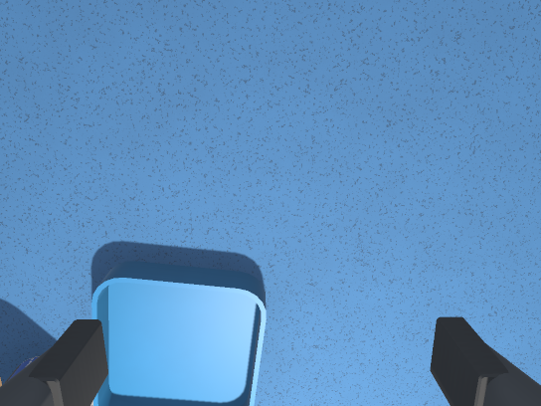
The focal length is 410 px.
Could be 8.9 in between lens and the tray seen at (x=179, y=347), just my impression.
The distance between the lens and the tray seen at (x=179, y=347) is 13.4 in.
